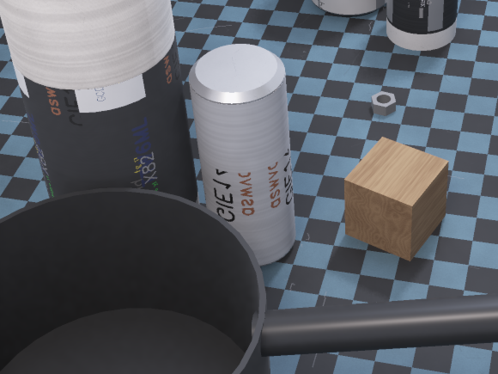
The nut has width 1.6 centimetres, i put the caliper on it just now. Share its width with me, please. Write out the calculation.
Actual size = 1.6 cm (from the question)
Answer: 1.6 cm
